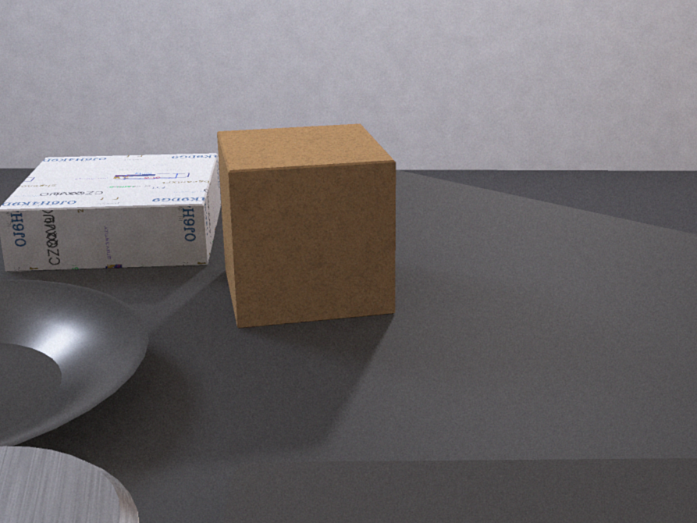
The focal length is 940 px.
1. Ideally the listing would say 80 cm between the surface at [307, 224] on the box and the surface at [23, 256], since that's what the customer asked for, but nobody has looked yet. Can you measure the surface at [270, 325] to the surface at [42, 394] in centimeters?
Close to 10.1 cm.
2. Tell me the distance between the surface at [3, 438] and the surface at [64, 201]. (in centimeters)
It's about 19 cm.
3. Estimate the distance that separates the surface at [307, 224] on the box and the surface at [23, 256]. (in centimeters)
Close to 16.1 cm.
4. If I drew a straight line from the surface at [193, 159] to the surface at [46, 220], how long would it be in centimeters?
~10.6 cm
